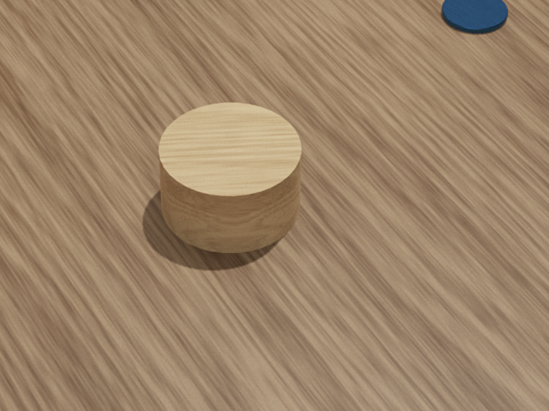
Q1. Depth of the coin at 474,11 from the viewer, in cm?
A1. 54.3cm

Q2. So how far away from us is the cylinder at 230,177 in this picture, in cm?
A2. 45.5cm

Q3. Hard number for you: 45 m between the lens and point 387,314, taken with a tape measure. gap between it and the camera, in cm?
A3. I think there's been a mix-up: it looks like 44.8cm, not 45 m.

